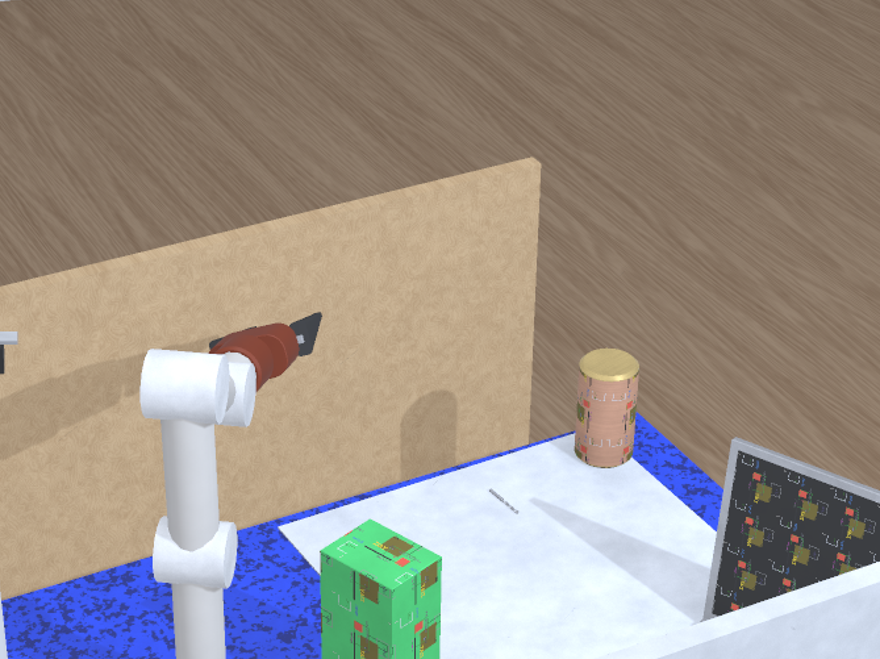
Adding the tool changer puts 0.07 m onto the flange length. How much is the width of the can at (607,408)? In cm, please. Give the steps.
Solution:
Depth ≈ 266.8 cm
Edge pixels: (577, 406), (635, 410)
Apparent span = √((635 − 577)² + (410 − 406)²) = 58 px
Focal length ≈ 2420 px
Actual span = depth × apparent span / focal length = 266.8 × 58 / 2420 = 6.4 cm
